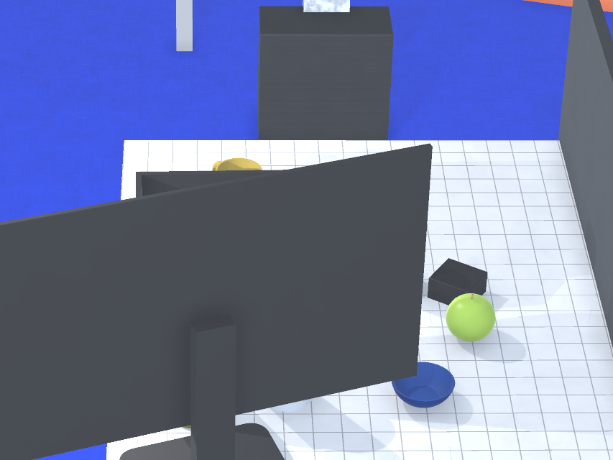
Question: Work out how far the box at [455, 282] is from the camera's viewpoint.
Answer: approximately 11 ft

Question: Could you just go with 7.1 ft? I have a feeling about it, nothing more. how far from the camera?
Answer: approximately 11 ft

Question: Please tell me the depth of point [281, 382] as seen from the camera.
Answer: approximately 9.8 ft

